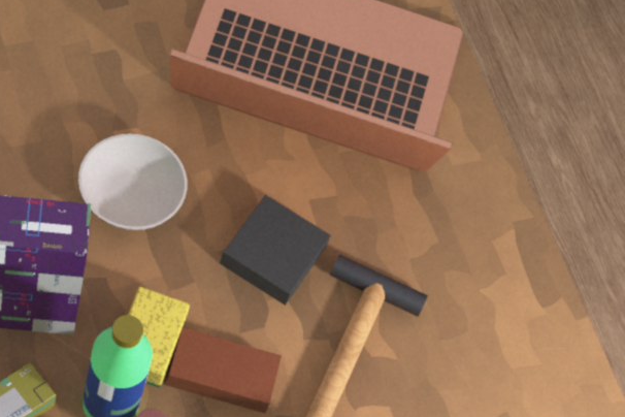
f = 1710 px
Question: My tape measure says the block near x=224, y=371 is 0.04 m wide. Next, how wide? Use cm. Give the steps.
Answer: True size ~ 4.0 cm (as stated)
There's nothing to calculate: the width is 4.0 cm.
